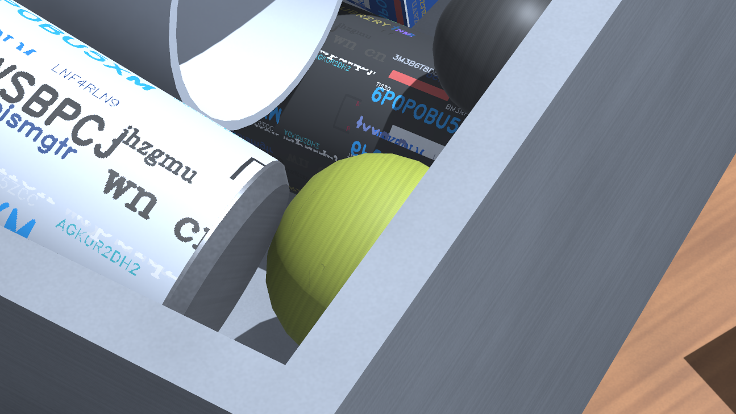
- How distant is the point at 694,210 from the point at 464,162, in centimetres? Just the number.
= 20.9
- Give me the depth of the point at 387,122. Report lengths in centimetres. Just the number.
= 46.6
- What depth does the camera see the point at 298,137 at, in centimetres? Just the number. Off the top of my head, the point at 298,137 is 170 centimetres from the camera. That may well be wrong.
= 47.9
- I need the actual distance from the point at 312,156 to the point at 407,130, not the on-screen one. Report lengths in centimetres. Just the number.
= 3.3
